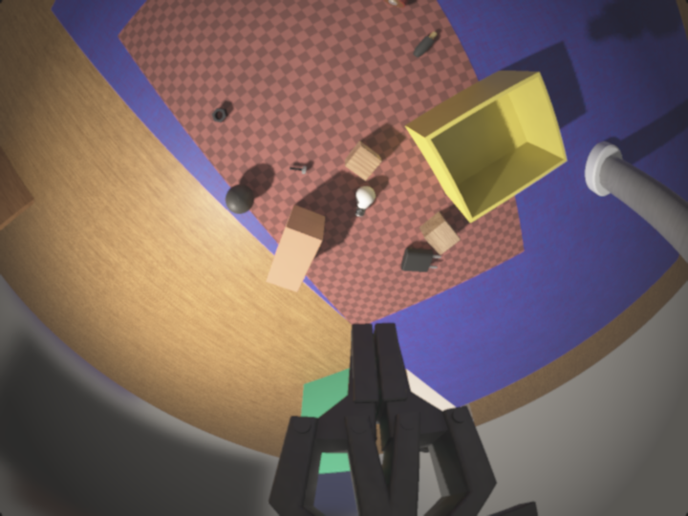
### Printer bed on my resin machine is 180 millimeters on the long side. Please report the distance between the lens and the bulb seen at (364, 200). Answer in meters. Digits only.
0.3

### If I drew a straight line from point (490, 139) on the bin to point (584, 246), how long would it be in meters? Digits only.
0.325

